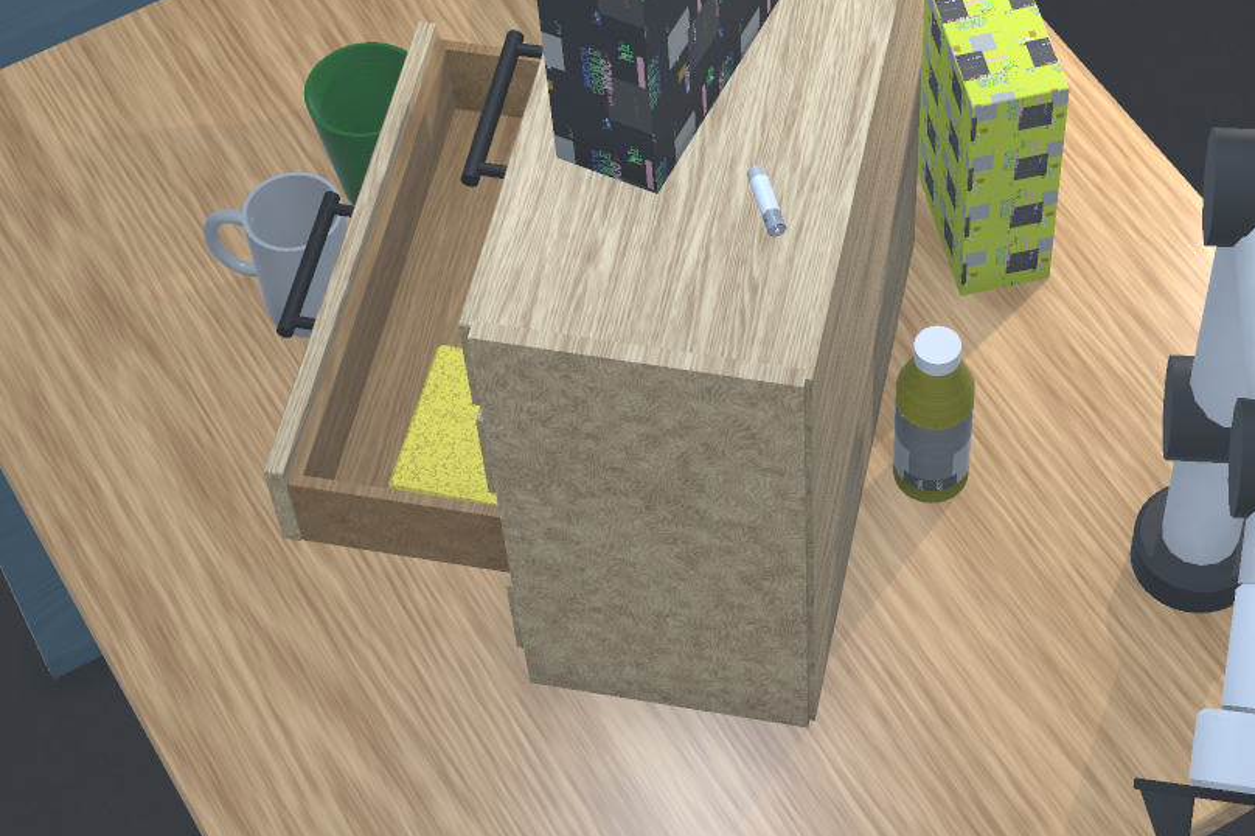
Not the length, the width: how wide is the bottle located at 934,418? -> 0.05m
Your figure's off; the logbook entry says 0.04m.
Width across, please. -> 0.04m
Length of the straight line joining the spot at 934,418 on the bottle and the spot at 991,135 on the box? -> 0.16m
